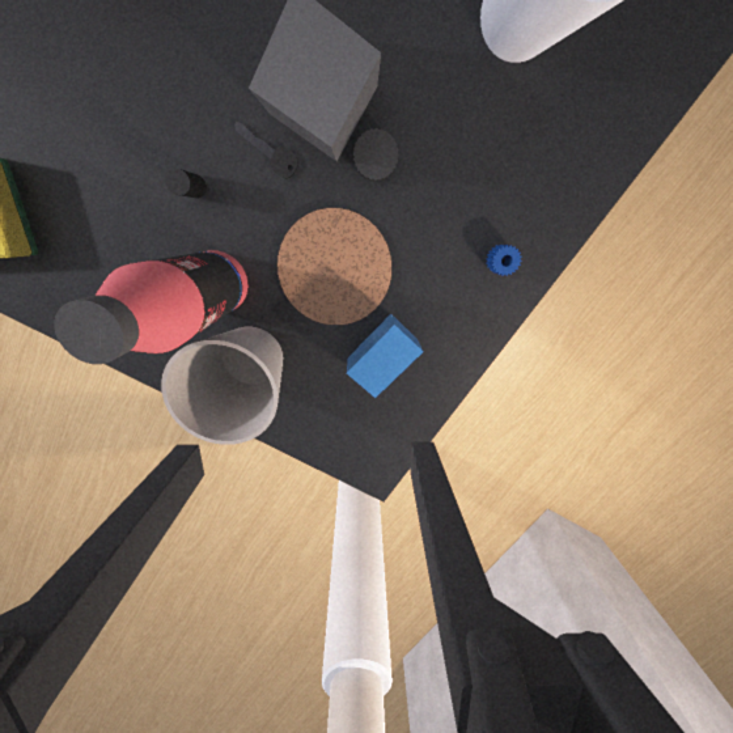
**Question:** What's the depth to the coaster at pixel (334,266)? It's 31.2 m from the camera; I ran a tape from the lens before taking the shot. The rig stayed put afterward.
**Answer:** It looks closer to 31.2 centimetres, so I'd double-check that 31.2 m.

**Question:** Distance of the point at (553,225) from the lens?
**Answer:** 30.7 centimetres.

